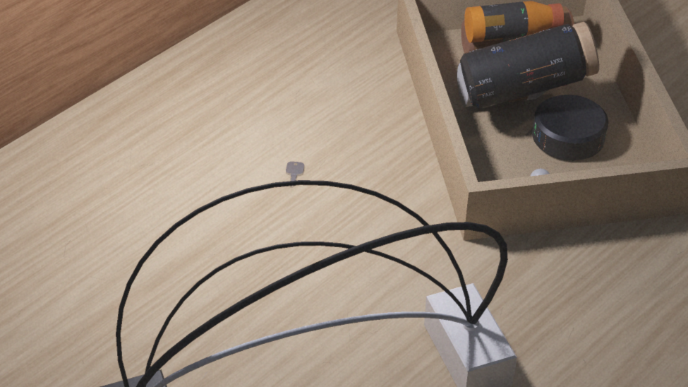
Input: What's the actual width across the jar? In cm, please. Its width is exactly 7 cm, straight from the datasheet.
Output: No need to estimate: it's 7 cm.
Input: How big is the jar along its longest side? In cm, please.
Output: 16 cm.
